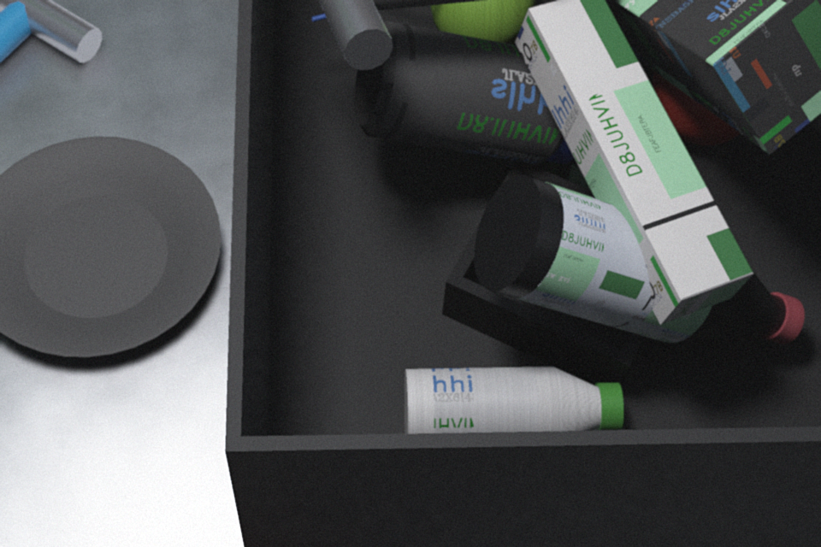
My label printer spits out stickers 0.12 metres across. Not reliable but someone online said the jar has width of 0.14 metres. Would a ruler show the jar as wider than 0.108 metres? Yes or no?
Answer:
No.
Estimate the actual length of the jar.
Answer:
0.121 metres.
